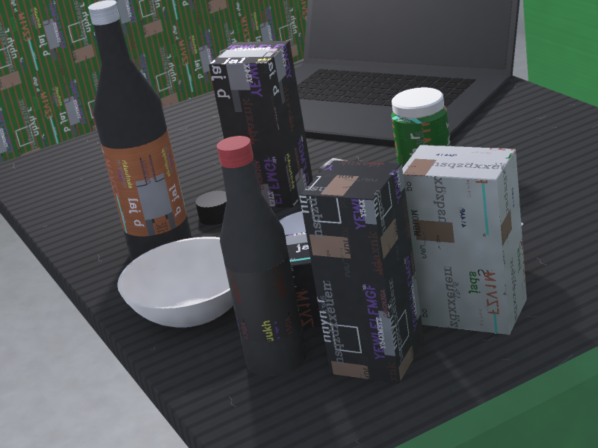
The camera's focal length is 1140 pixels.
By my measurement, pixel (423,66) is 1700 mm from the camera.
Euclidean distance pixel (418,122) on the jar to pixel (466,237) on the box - 328 mm.
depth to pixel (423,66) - 1700 mm.
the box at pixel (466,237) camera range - 1050 mm.
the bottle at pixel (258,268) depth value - 1030 mm.
